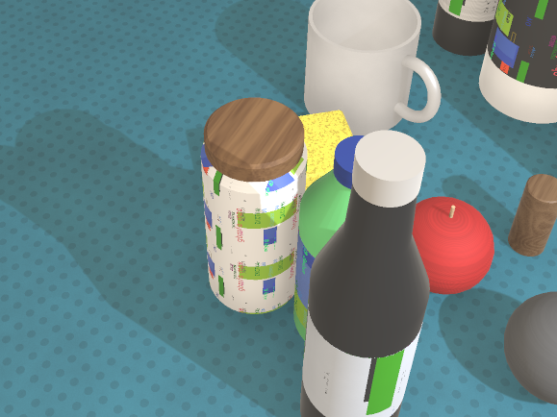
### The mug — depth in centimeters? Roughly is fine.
63cm

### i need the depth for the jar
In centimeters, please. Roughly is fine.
47cm

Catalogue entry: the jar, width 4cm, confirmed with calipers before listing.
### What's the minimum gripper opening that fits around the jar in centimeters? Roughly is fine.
4cm

